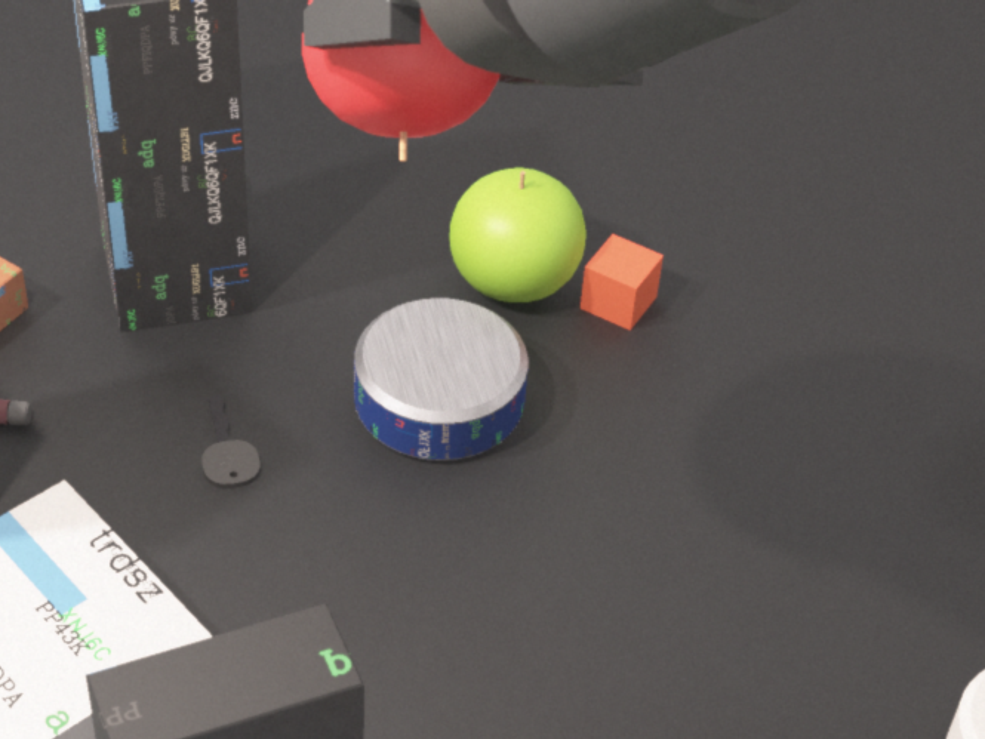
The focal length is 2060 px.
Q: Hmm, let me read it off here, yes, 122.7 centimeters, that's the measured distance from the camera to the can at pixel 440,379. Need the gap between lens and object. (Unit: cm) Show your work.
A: Depth: about 122.7 cm (your figure)
No estimate is needed, so the answer is 122.7 cm.
